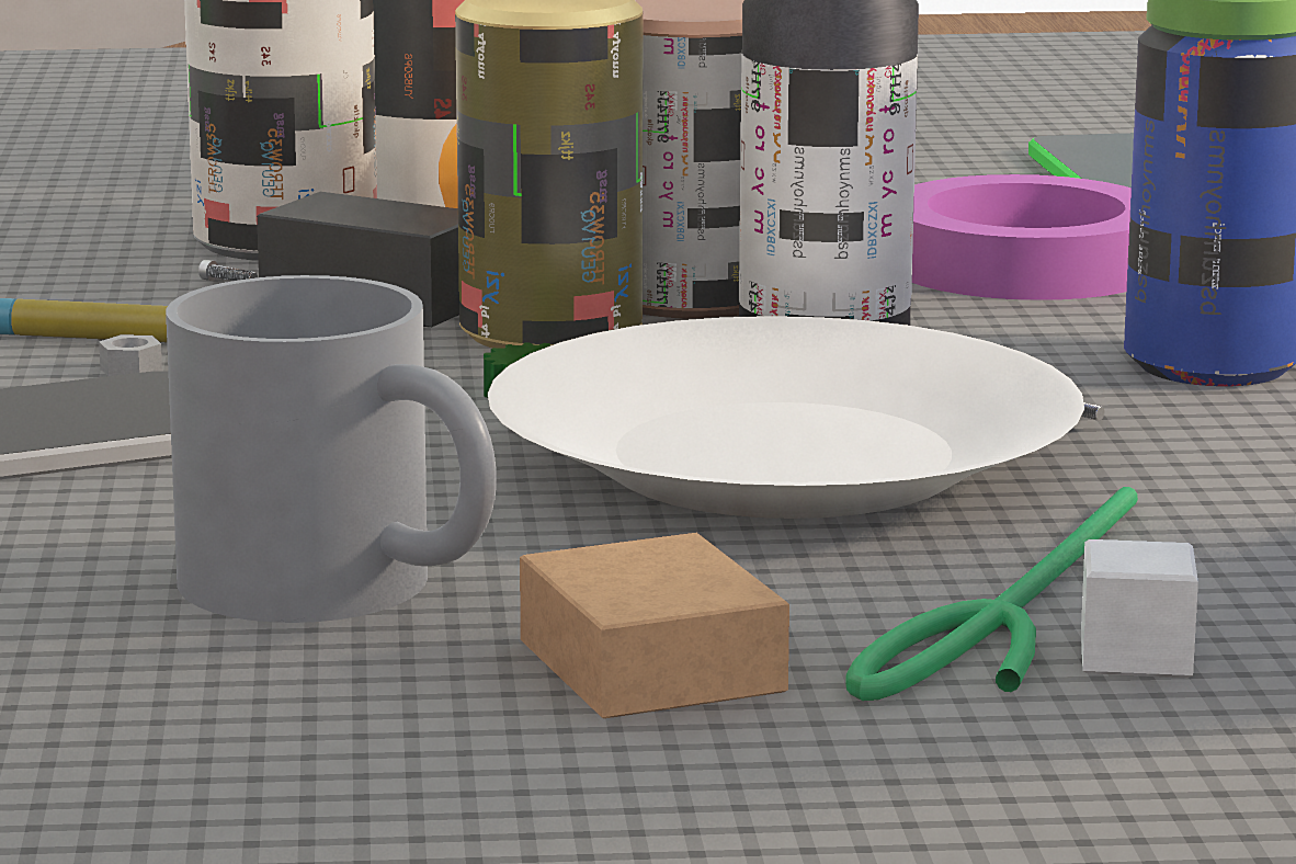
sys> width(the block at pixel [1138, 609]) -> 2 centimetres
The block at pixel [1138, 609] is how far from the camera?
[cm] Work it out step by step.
Real span ~ 2.0 cm (as stated)
Opposite edges: (1083, 606), (1195, 610)
Apparent span = sqrt((1195 - 1083)**2 + (610 - 606)**2) = 112 px
Focal length ~ 3350 px
Distance = focal length * real span / apparent span = 3350 * 2.0 / 112 = 59.8 cm
